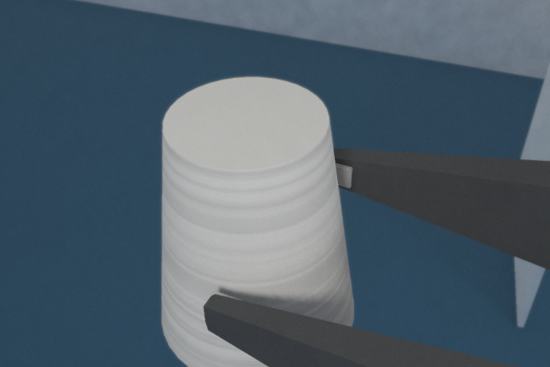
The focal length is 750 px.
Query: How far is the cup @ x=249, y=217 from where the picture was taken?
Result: 21.6cm
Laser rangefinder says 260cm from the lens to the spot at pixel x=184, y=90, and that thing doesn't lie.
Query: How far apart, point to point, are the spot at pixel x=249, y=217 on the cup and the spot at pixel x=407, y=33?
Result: 268.7cm
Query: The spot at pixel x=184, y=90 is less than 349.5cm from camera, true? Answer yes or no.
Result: yes
